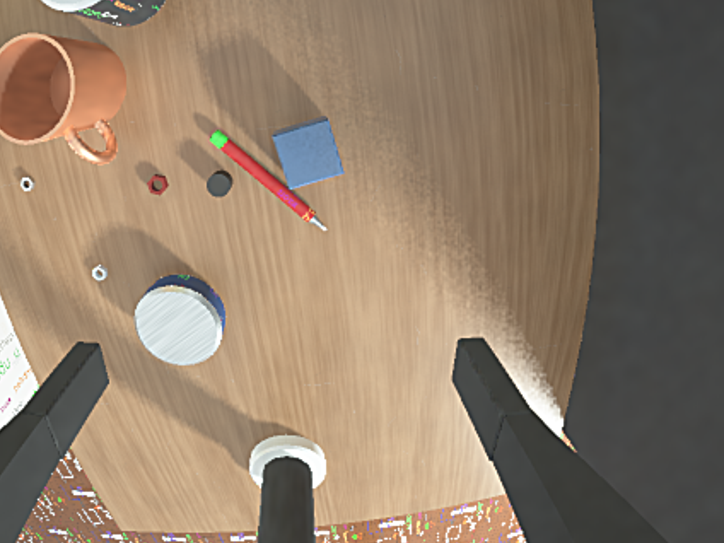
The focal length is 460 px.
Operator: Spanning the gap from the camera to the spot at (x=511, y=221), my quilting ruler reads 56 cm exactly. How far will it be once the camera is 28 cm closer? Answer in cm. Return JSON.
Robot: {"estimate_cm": 28}
